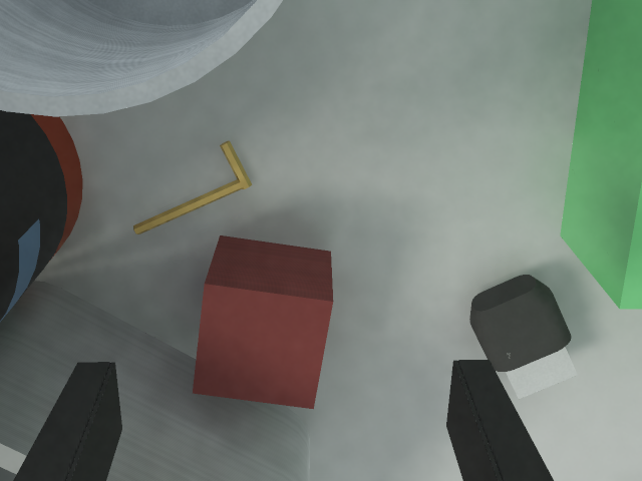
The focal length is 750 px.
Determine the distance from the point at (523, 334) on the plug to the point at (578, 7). Approximately 93 mm
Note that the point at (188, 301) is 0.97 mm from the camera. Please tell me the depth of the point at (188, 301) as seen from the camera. It looks closer to 235 mm, so I'd double-check that 0.97 mm.
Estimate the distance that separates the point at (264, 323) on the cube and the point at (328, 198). Approximately 45 mm
